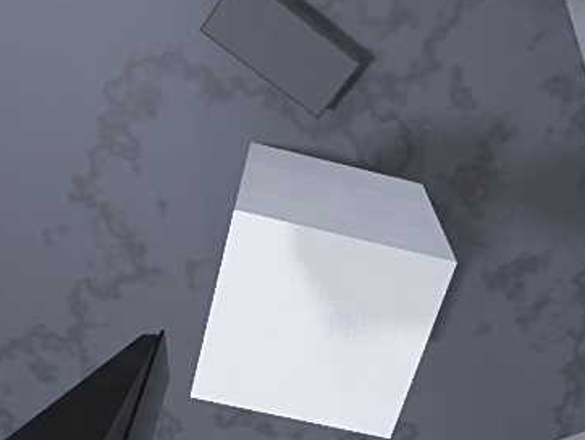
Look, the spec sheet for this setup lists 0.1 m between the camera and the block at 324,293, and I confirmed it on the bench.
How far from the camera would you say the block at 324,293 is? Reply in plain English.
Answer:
Seen from the camera, the block at 324,293 lies at a depth of 0.1 m.
